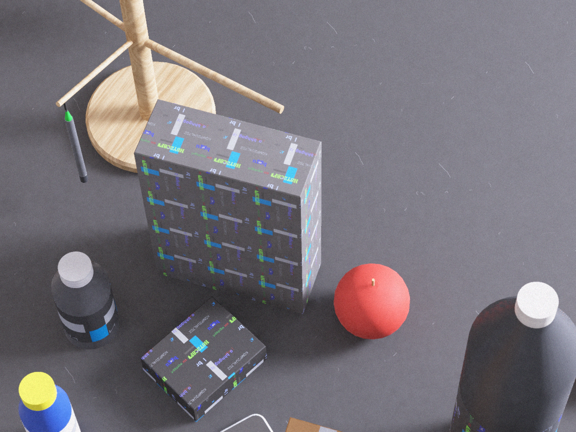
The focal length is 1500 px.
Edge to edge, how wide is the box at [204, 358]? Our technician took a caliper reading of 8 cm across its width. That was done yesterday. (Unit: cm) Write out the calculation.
Physical size = 8.0 cm (your figure)
There's nothing to calculate: the width is 8.0 cm.
